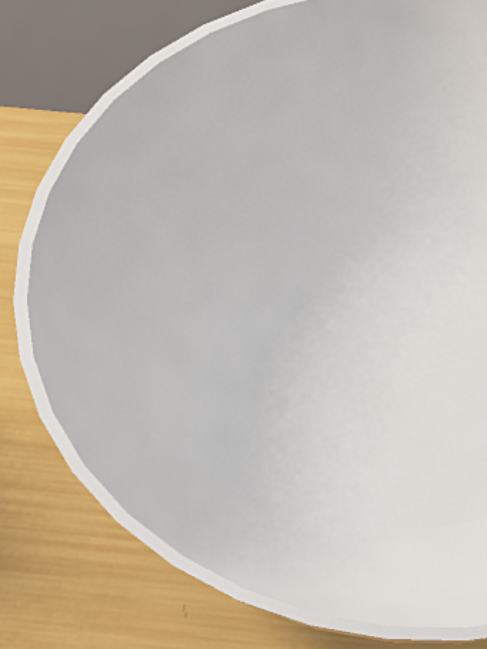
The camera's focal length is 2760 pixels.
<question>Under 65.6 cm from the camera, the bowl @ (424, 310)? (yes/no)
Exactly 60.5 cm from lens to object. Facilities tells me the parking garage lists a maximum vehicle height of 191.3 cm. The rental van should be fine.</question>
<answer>Yes</answer>
